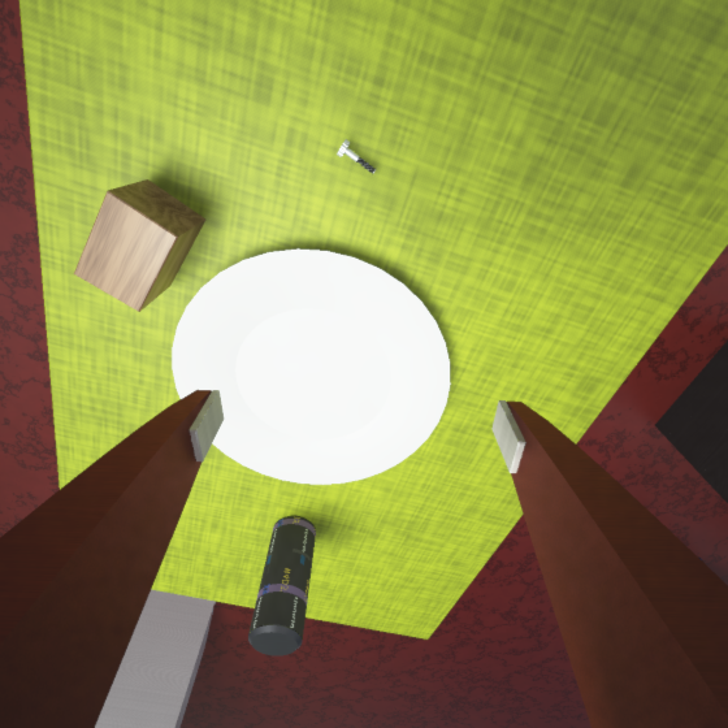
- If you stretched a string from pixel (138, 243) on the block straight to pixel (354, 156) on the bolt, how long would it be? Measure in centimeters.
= 16.2
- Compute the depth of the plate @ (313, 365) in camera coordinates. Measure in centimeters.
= 39.5
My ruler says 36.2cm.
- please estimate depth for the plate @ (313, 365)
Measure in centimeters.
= 36.2
